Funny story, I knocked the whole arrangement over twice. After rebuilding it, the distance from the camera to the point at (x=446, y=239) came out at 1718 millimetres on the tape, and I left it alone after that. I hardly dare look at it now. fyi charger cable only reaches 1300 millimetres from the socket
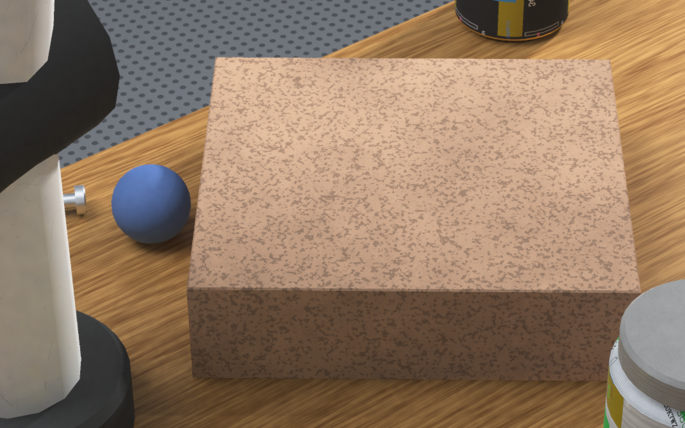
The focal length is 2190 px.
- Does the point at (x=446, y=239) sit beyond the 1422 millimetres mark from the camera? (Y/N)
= Y
